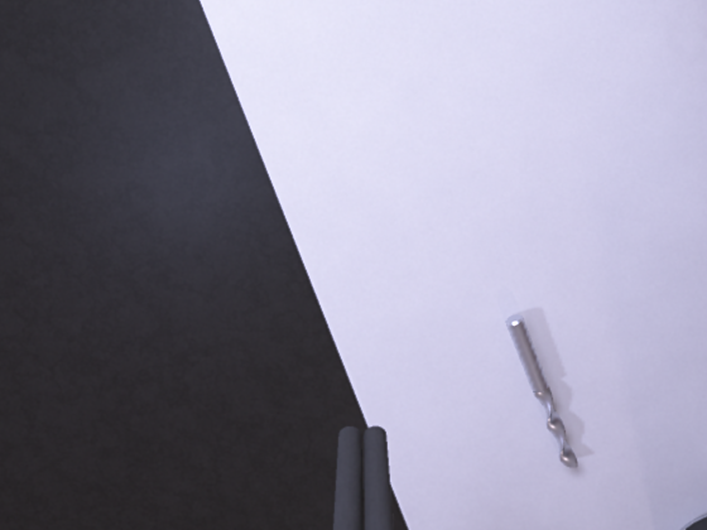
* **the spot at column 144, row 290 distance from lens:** 48.6 inches
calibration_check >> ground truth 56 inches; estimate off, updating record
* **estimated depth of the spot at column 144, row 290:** 56 inches
